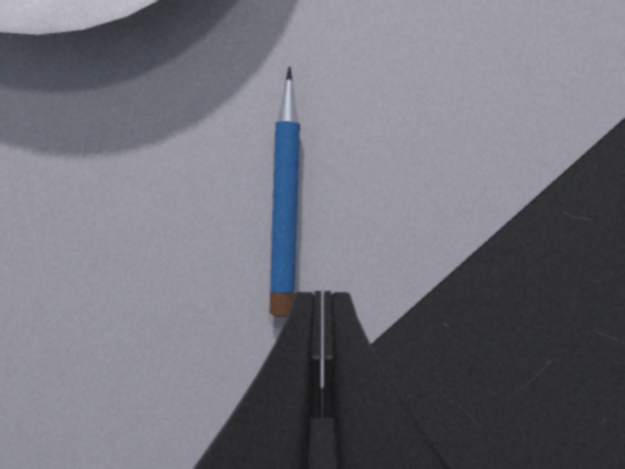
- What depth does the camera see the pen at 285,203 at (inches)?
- 6.6 inches from the camera.
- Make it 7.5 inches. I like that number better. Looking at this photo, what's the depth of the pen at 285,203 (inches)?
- Maybe 6.6 inches.
